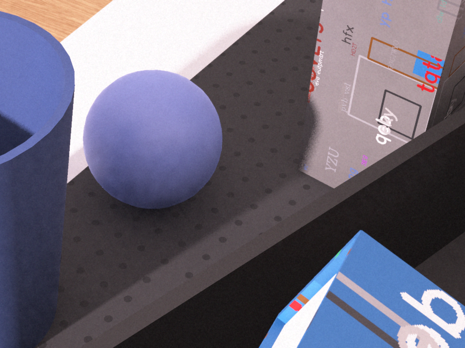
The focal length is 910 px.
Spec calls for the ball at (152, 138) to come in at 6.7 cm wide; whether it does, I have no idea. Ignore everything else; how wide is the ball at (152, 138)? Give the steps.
Depth ≈ 35.9 cm
Edge pixels: (83, 139), (222, 139)
Span in the image = 222 - 83 = 139 px
Actual span = depth * span in the image / focal length = 35.9 * 139 / 910 = 5.5 cm
